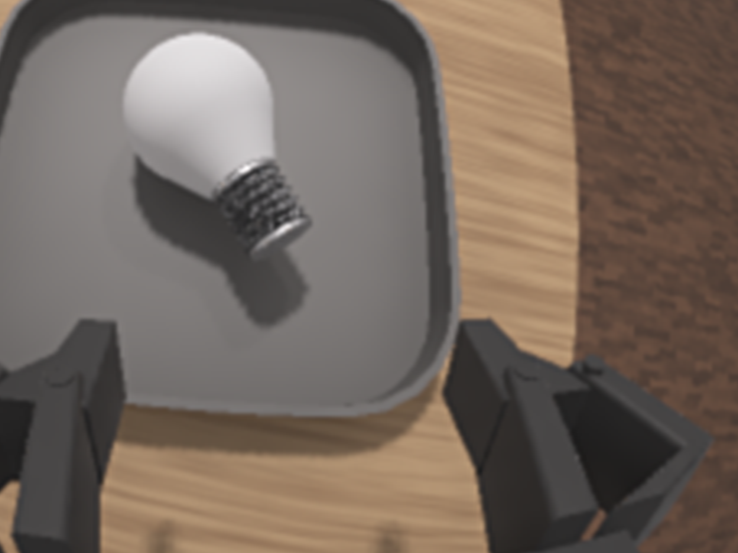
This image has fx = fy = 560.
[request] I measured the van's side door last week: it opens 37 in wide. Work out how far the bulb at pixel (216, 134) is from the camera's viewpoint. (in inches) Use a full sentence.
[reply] The camera sees the bulb at pixel (216, 134) at a depth of 6.7 in.
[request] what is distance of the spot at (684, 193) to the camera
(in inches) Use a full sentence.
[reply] In camera coordinates, the spot at (684, 193) has a depth of 55 in.
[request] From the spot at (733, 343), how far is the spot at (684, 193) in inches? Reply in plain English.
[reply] Straight-line distance, the spot at (733, 343) to the spot at (684, 193): 16.8 in.
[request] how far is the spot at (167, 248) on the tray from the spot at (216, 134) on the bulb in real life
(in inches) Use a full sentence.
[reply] The straight-line distance between the spot at (216, 134) on the bulb and the spot at (167, 248) on the tray is 2.2 in.
